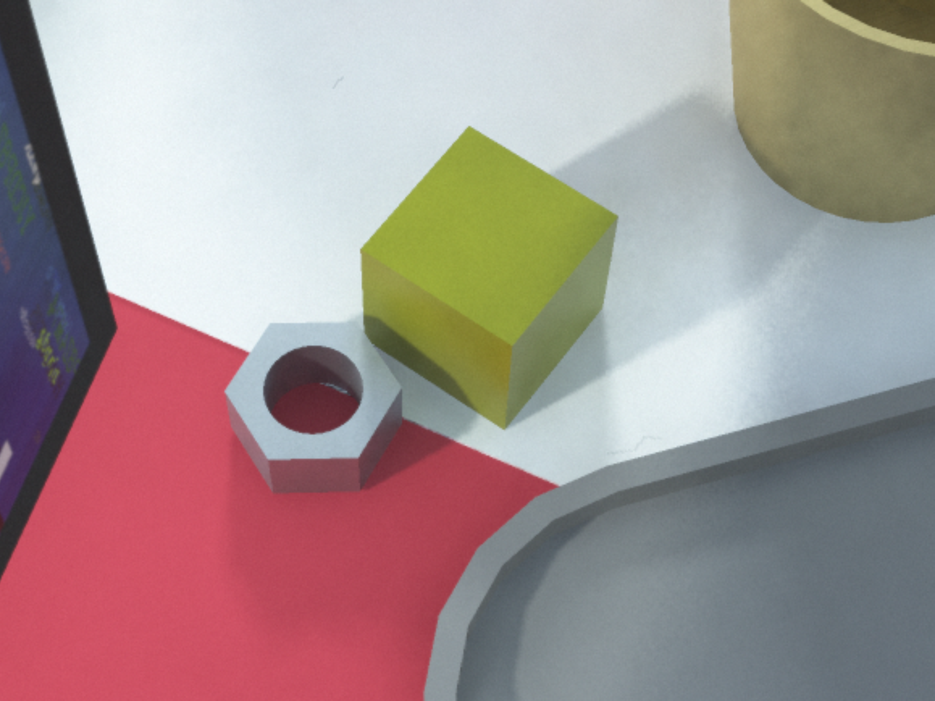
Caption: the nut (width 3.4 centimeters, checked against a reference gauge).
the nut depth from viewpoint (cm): 40
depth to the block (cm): 37.8
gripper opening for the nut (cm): 3.4
